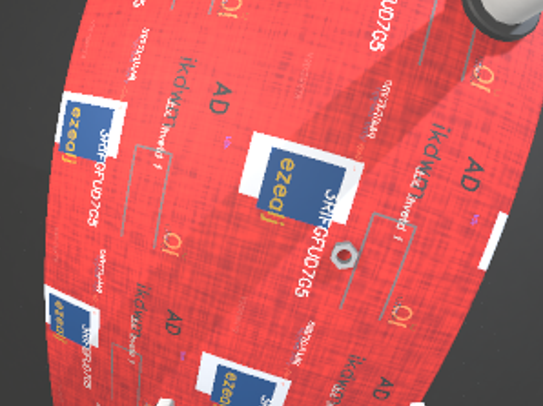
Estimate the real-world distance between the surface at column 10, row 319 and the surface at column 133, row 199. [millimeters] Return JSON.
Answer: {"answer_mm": 1913}
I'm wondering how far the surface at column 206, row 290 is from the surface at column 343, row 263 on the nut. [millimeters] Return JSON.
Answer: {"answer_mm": 165}
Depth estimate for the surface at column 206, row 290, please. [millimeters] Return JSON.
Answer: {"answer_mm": 436}
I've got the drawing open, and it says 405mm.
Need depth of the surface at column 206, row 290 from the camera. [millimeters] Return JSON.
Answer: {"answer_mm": 405}
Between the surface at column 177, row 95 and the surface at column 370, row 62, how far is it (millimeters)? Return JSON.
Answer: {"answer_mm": 196}
